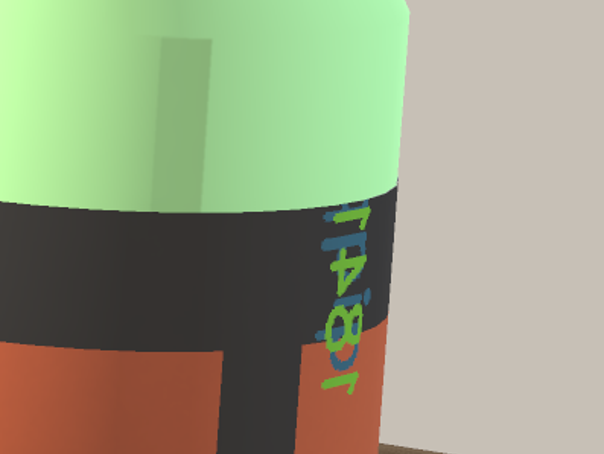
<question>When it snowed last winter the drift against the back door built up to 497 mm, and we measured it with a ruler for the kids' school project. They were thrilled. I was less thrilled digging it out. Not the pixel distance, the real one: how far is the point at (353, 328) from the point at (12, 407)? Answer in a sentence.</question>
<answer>The direct distance between the point at (353, 328) and the point at (12, 407) works out to 35 mm.</answer>
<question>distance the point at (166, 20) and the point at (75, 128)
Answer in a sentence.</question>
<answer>Going straight from the point at (166, 20) to the point at (75, 128) covers 13 mm.</answer>
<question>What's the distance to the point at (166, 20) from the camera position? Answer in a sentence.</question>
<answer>The distance between the lens and the point at (166, 20) is 392 mm.</answer>
